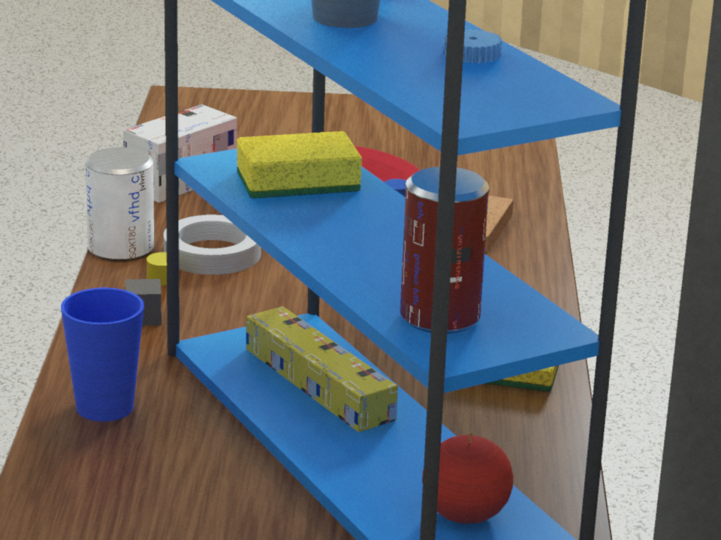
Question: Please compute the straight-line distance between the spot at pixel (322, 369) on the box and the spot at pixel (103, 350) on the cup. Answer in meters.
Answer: 0.21

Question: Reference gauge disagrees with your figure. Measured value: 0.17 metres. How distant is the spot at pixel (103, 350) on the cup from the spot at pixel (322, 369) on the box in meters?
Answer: 0.17

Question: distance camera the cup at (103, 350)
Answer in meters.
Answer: 1.52

